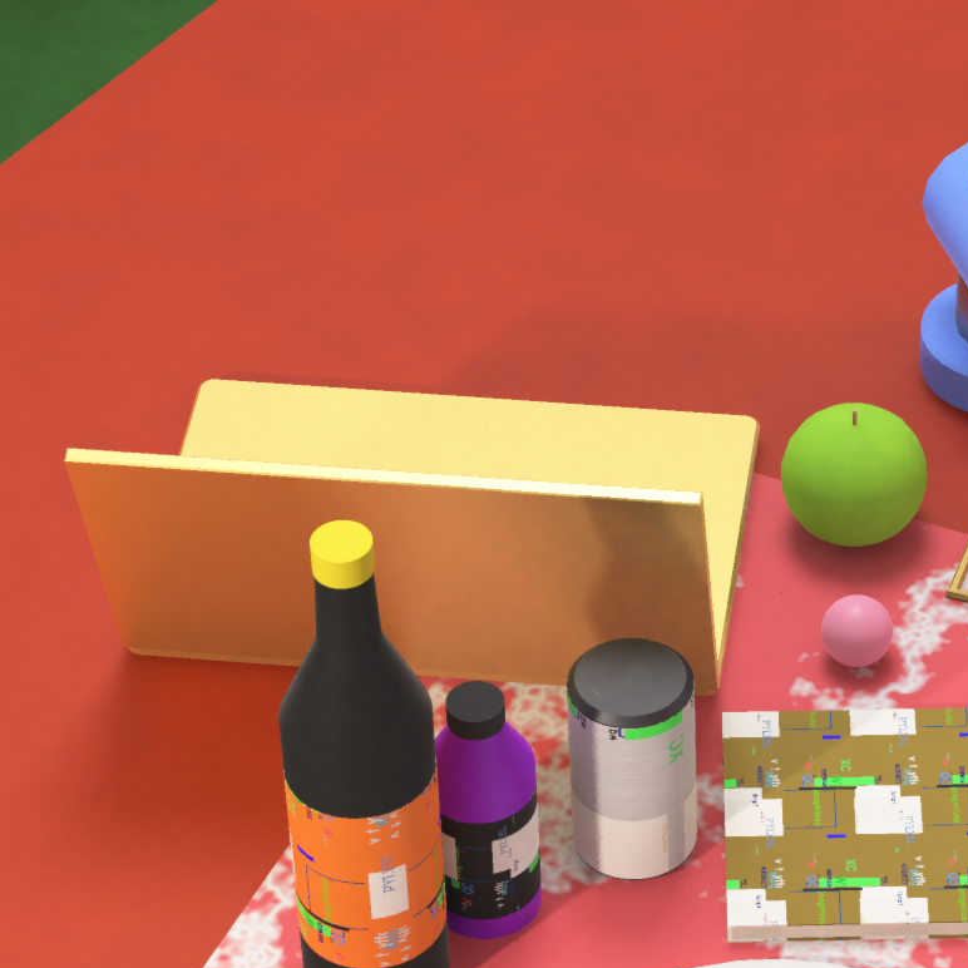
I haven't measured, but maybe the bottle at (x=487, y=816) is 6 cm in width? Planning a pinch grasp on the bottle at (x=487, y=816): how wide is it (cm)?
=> around 5 cm
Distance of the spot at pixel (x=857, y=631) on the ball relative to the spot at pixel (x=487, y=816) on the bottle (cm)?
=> around 28 cm
